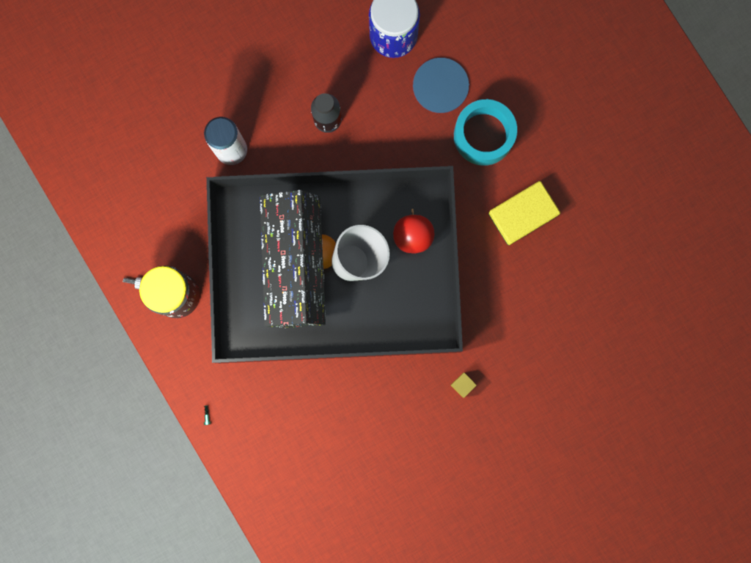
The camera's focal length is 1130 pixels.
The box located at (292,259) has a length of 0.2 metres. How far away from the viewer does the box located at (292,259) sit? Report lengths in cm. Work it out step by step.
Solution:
Physical span ≈ 20.0 cm (your figure)
Endpoints: (289, 191), (295, 326)
Apparent span = √((295 − 289)² + (326 − 191)²) = 135 px
Distance from the camera = focal length × physical span ÷ apparent span = 1130 × 20.0 ÷ 135 = 167.4 cm
